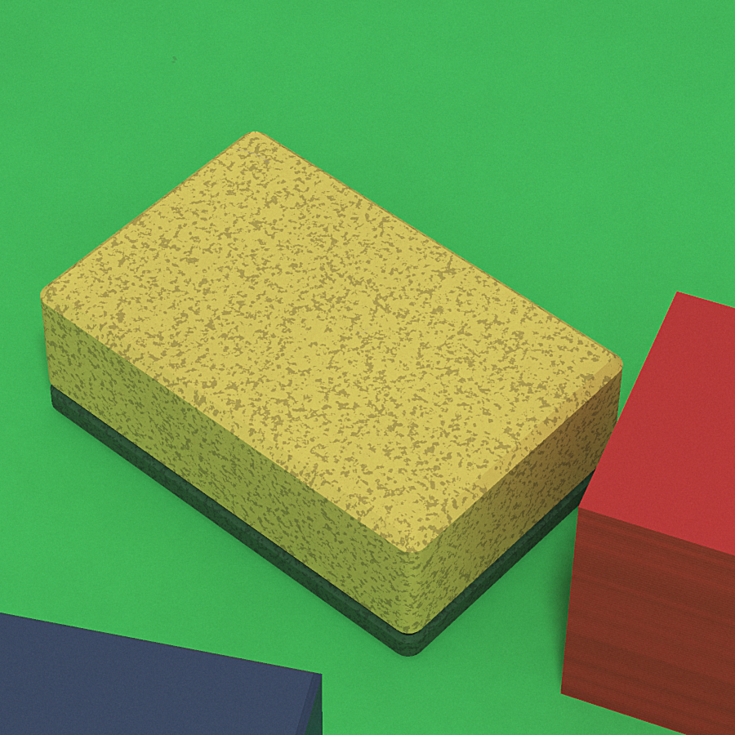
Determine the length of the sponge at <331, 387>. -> roughly 9.9 cm
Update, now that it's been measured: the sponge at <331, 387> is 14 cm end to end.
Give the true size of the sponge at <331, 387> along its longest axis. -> 14 cm
